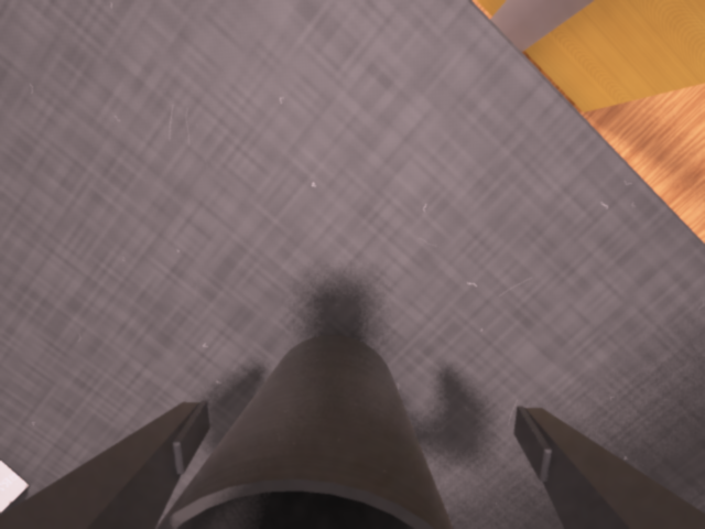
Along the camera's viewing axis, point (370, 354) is 7 in out.
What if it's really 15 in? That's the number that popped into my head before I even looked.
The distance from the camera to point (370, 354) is 7 in.
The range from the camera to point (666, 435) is 7.7 in.
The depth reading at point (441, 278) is 7 in.
